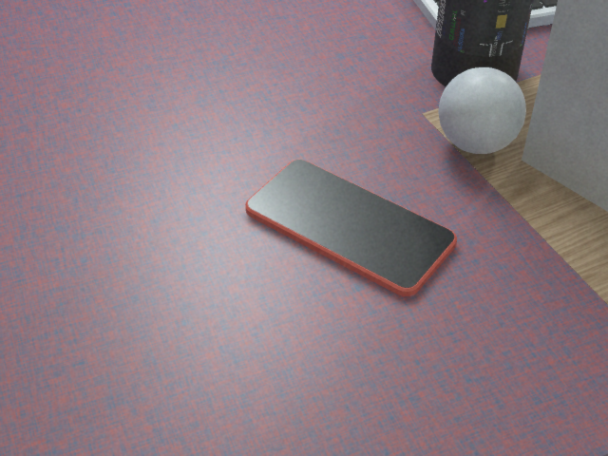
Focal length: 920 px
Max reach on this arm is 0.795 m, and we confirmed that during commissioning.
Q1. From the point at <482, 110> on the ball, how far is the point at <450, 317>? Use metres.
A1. 0.166 m

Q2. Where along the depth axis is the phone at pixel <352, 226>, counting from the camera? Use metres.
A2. 0.66 m

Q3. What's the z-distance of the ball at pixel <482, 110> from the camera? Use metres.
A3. 0.682 m

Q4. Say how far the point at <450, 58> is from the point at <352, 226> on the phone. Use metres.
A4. 0.199 m

